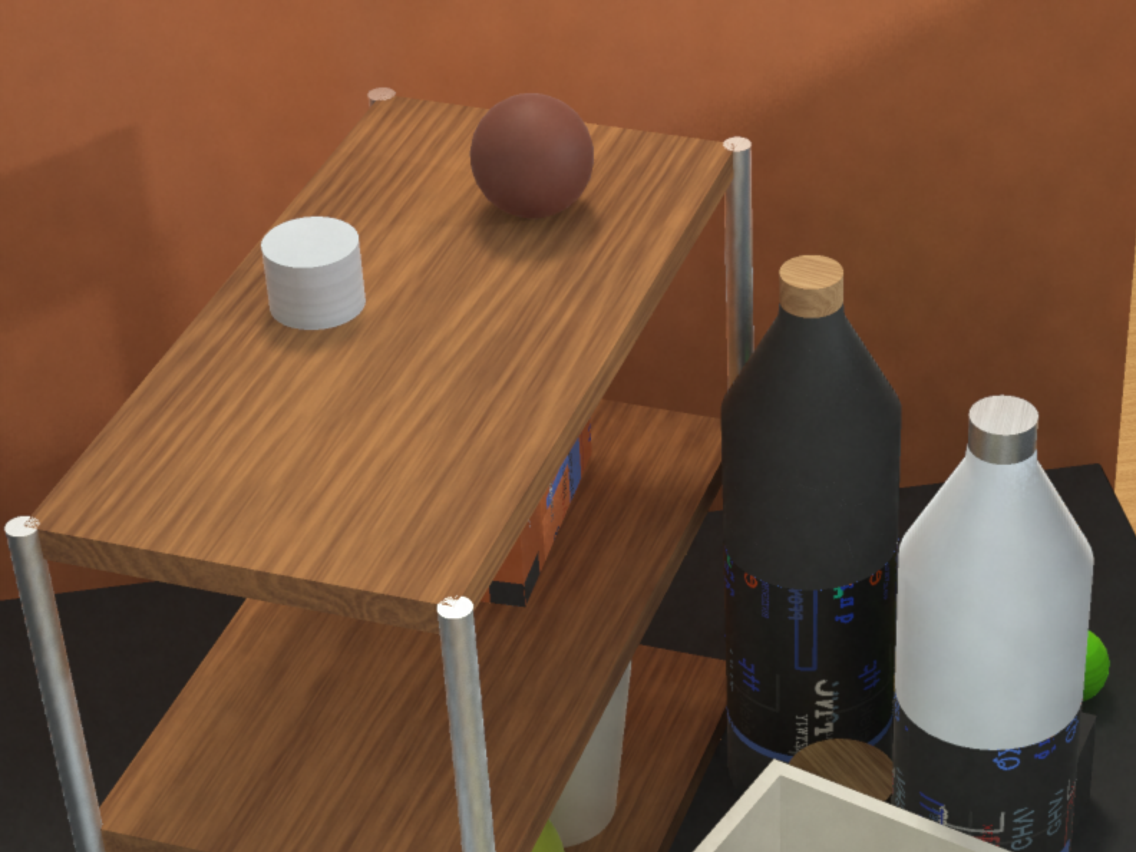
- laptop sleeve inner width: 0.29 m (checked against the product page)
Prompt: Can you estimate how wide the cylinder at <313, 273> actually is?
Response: 0.04 m

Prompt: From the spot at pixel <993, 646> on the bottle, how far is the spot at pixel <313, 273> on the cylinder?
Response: About 0.34 m apart.

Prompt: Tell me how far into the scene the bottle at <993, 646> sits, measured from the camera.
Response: 1.24 m or so.

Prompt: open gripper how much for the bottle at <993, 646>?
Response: I'd estimate 0.09 m.

